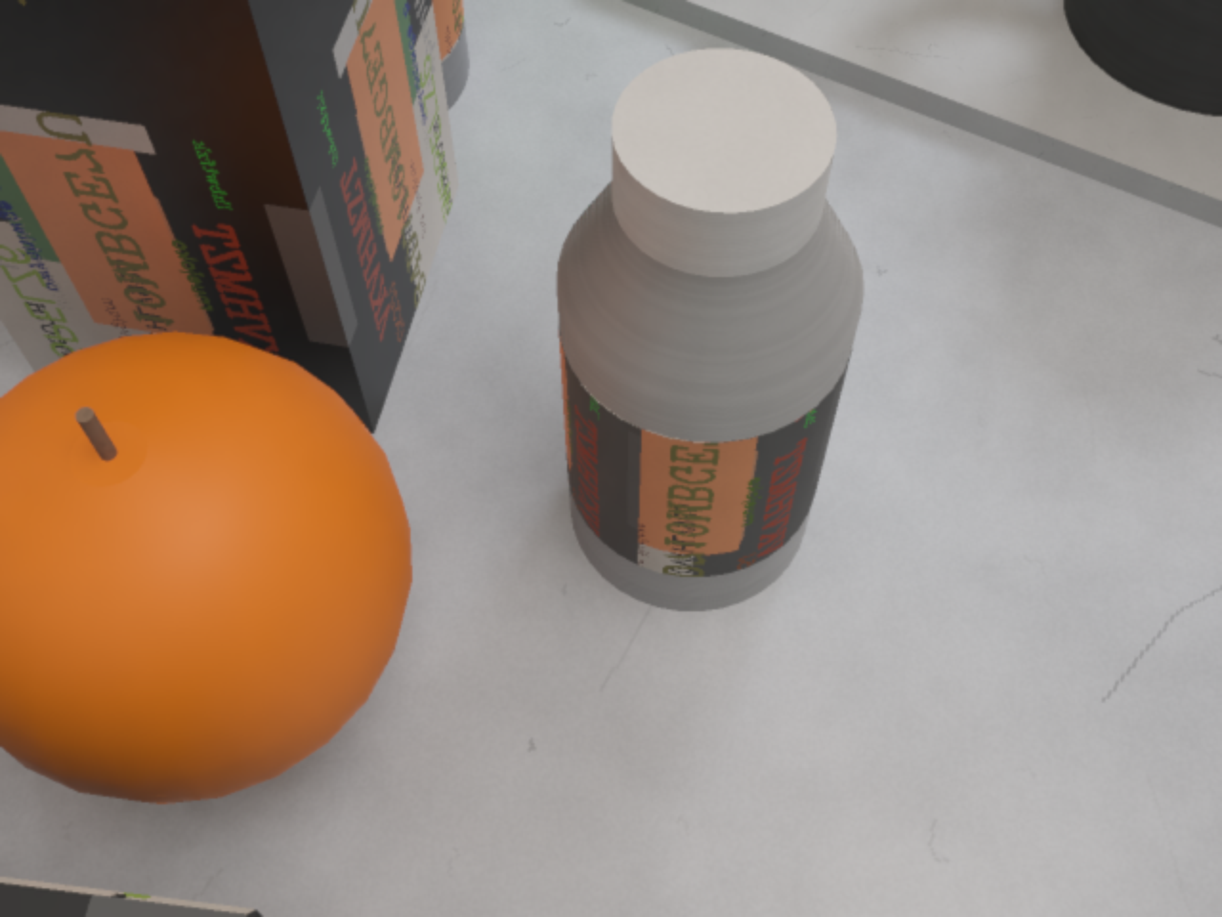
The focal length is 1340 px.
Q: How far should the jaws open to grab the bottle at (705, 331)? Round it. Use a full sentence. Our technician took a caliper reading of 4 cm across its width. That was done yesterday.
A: The bottle at (705, 331) measures 4 cm across.
